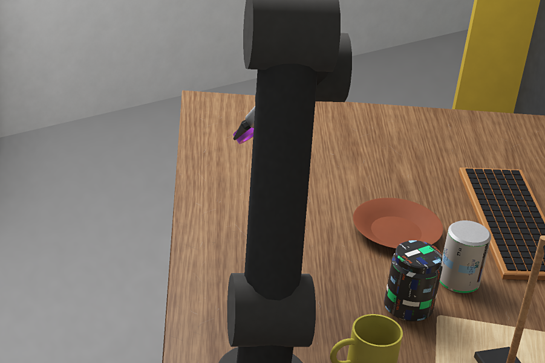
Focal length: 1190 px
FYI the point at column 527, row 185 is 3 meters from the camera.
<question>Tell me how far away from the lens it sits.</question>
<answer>You said it's 3 meters.</answer>
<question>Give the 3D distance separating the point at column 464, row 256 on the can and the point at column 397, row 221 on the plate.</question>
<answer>I get 0.3 meters.</answer>
